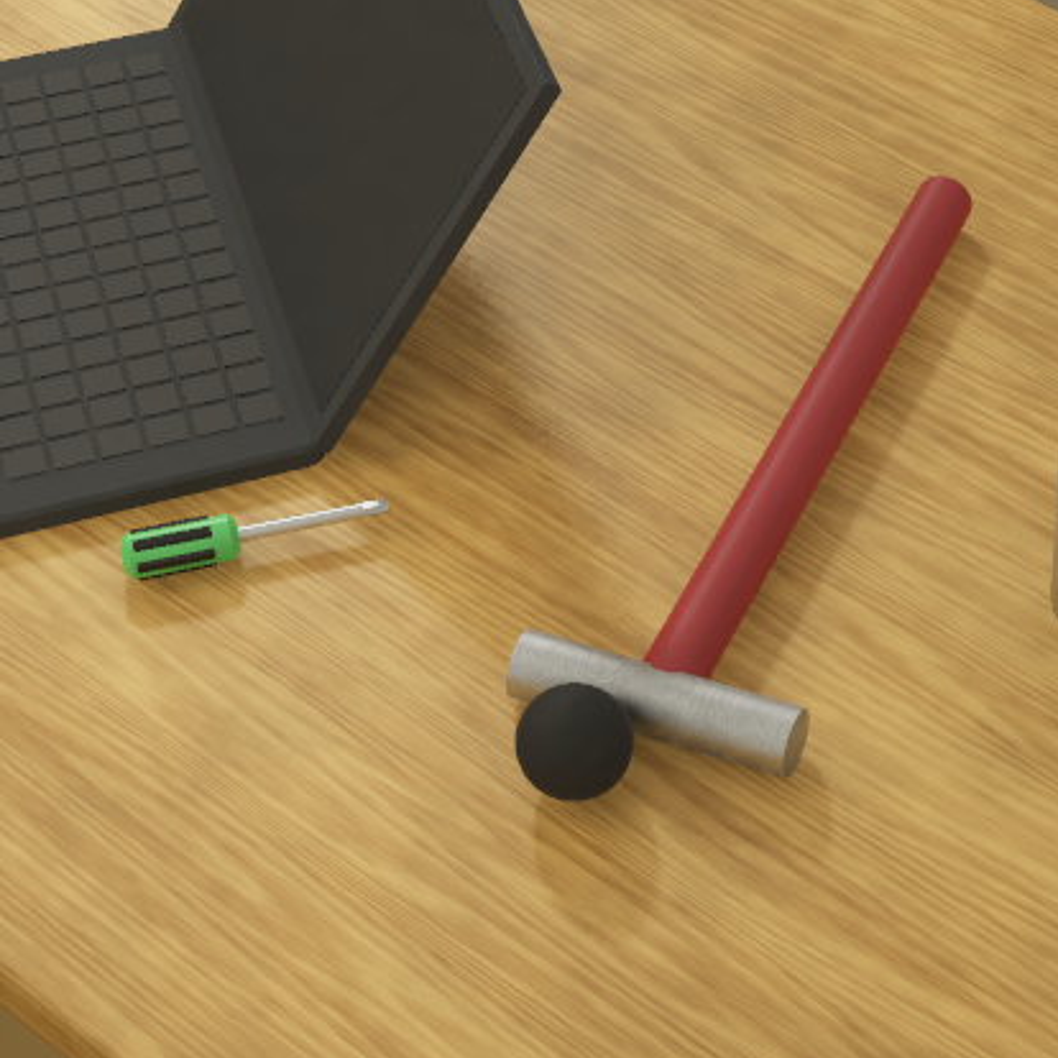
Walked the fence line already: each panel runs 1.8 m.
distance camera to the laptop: 1.374 m
